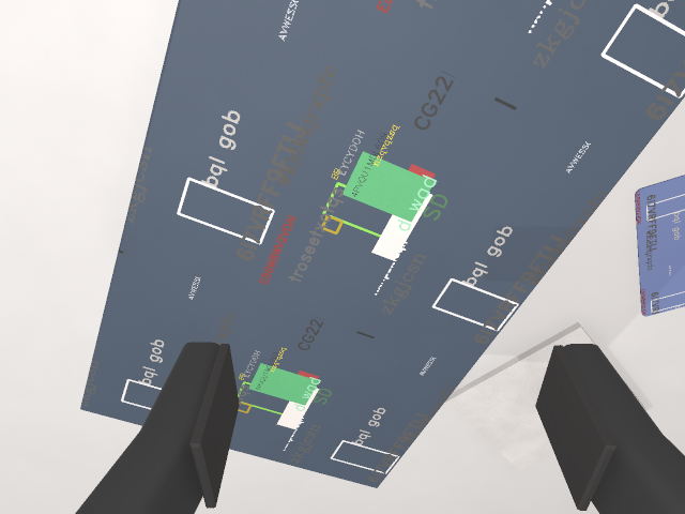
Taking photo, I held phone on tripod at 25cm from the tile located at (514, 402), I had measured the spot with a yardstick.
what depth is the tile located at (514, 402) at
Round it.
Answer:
25cm
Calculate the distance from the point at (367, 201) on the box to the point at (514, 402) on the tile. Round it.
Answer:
about 18cm
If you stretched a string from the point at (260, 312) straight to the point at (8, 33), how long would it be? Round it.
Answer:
about 13cm
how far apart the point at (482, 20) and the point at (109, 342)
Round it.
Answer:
about 12cm
